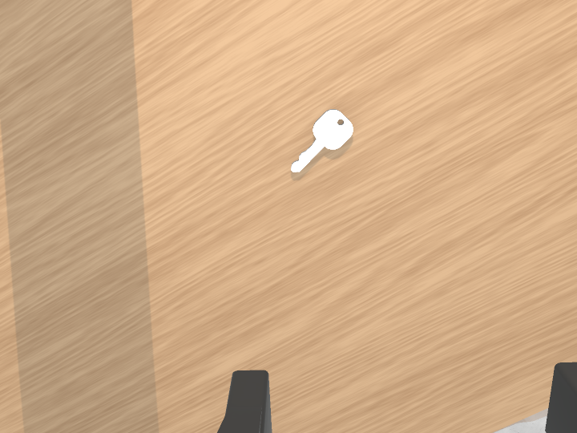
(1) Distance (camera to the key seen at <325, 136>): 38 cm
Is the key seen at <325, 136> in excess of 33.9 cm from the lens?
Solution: yes
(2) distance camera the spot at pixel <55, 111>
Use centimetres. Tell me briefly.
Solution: That's 38 cm.
